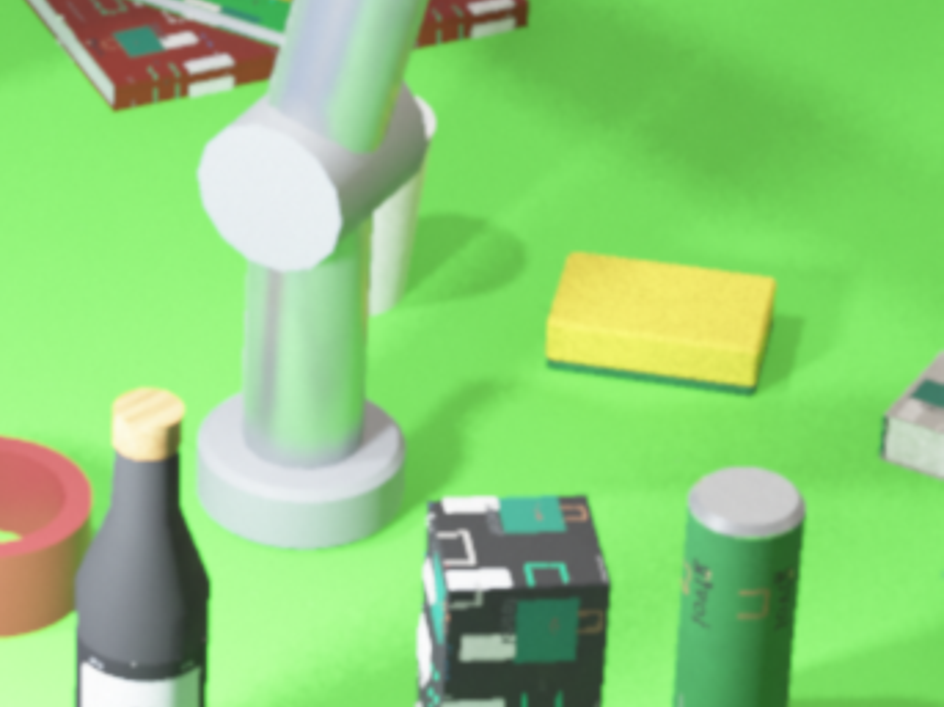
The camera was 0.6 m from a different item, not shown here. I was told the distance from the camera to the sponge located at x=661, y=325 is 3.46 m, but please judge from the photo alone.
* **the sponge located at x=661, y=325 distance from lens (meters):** 3.54
